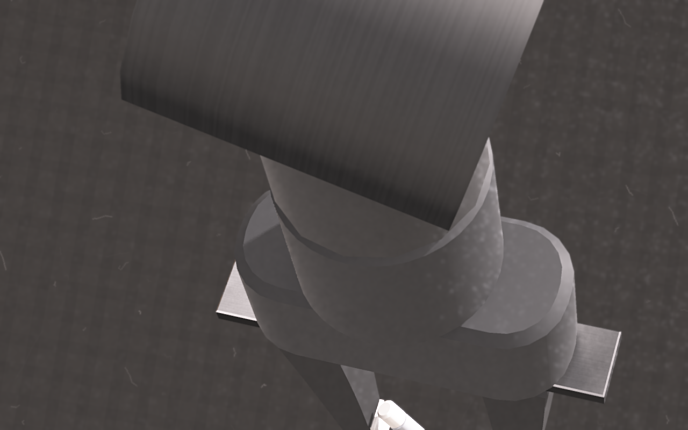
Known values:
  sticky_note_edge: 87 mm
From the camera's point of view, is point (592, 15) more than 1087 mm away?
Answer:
yes
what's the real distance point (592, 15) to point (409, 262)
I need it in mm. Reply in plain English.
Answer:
approx 1083 mm
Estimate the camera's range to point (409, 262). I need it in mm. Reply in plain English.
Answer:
About 526 mm from the camera.
